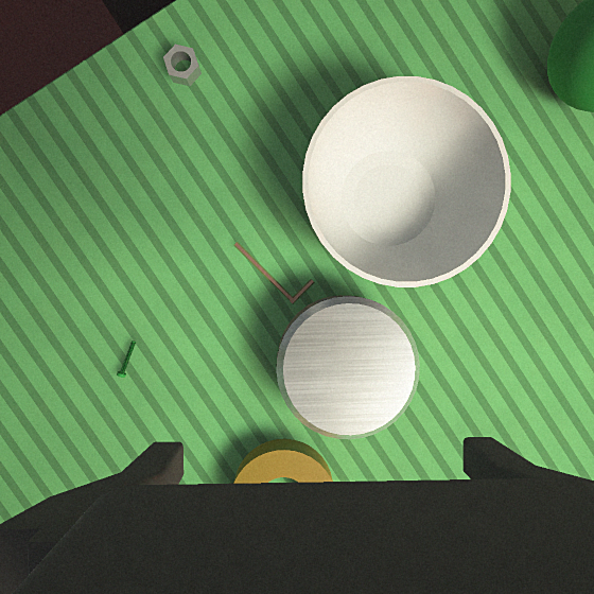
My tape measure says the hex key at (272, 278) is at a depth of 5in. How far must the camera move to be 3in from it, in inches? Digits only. 2
